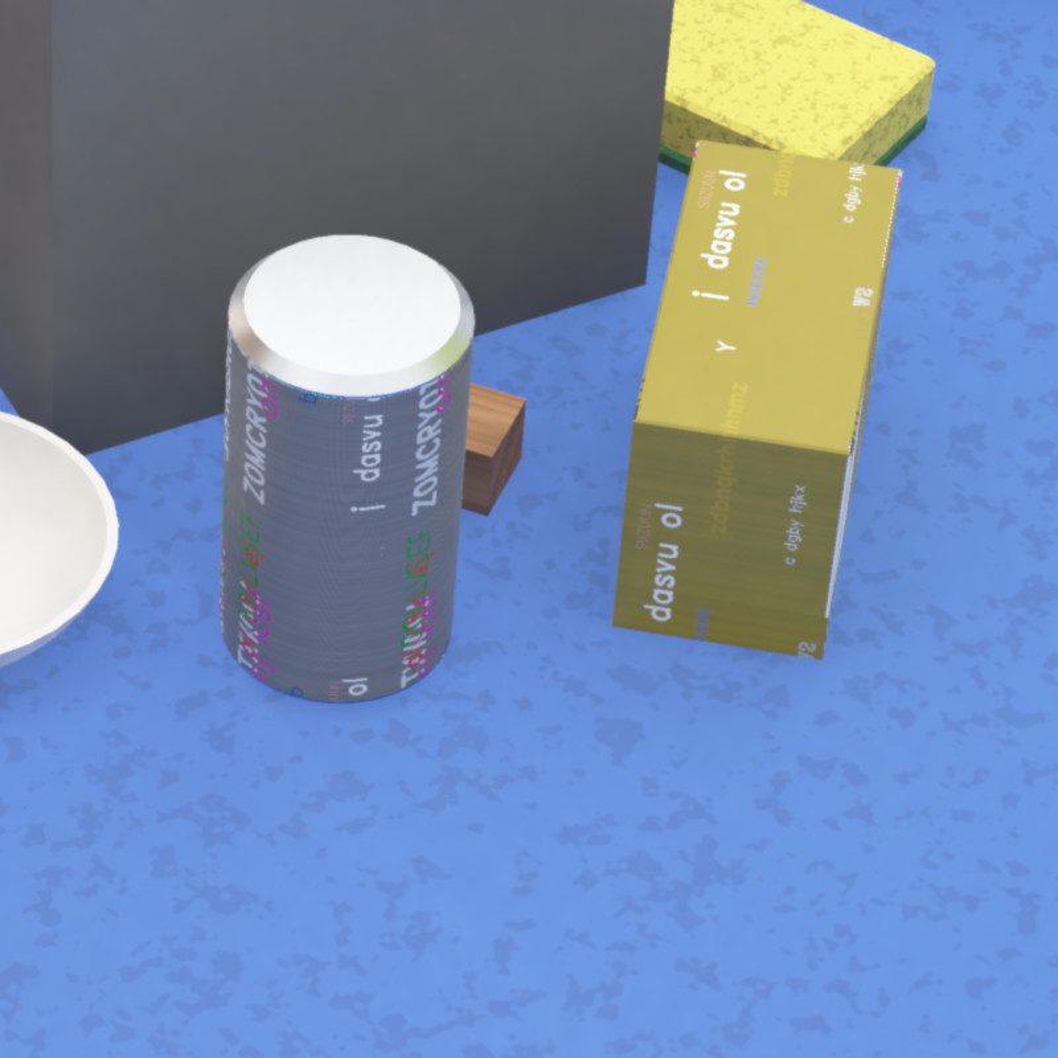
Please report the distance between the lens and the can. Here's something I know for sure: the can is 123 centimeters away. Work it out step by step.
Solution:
Depth ~ 123.0 cm (from the question)
No estimate is needed, so the answer is 123.0 cm.
